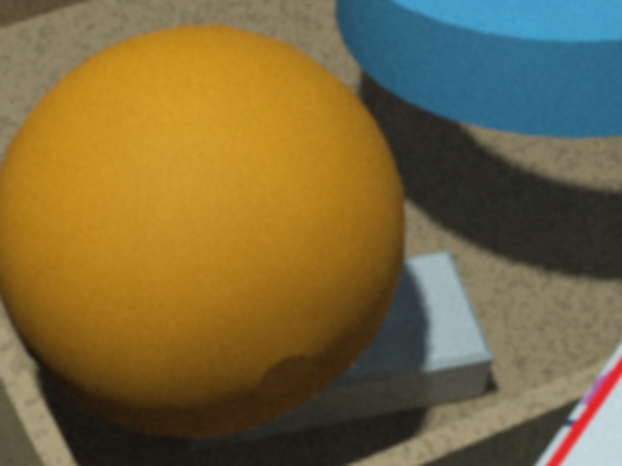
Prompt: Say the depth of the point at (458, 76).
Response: approximately 38.4 centimetres

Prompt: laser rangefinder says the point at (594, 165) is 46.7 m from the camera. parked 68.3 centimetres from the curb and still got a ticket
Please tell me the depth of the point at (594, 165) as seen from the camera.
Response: About 46.7 centimetres, going by the photo. Is 46.7 m a typo?

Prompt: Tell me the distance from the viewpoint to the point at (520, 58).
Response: approximately 37.4 centimetres

